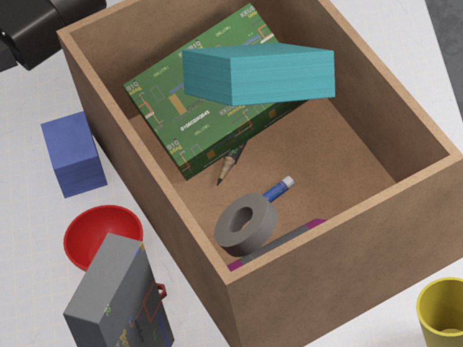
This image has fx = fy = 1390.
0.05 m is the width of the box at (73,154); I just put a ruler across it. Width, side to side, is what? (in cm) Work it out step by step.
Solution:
Real span = 5.0 cm (from the question)
So the width is 5.0 cm.
